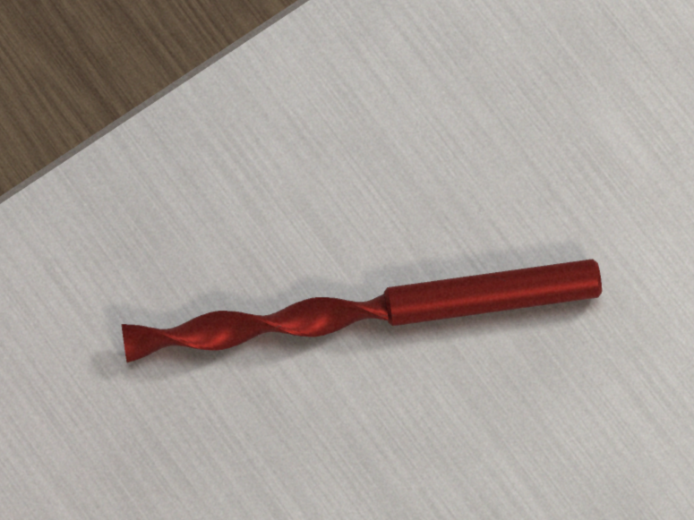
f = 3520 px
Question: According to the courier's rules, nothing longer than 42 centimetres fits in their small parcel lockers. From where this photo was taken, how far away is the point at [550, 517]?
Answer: 62.8 centimetres

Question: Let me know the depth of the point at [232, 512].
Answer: 62.9 centimetres

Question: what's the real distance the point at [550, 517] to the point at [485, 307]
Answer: 4 centimetres

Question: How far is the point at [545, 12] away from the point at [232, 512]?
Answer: 11.2 centimetres

